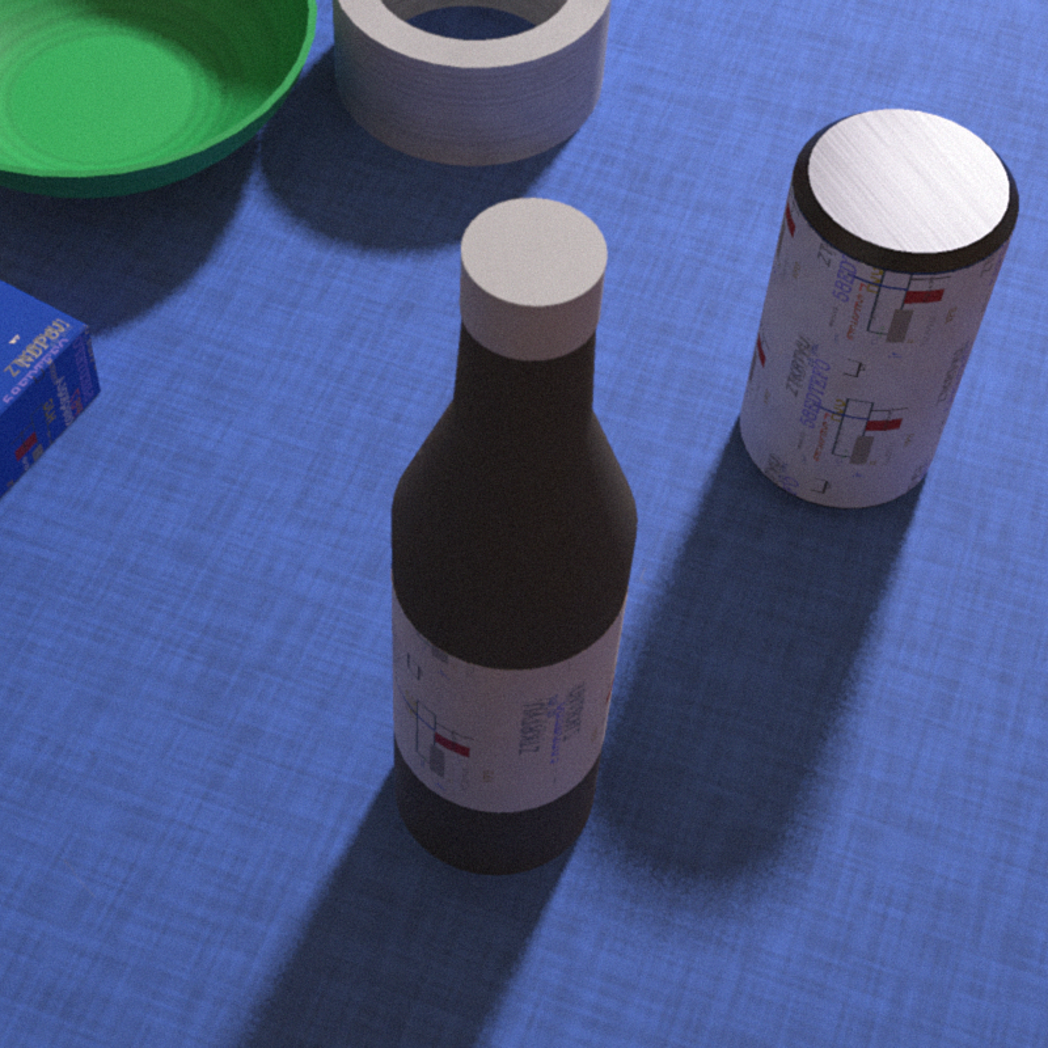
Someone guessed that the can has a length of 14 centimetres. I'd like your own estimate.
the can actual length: 13.1 centimetres
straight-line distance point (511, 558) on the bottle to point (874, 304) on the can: 17.4 centimetres
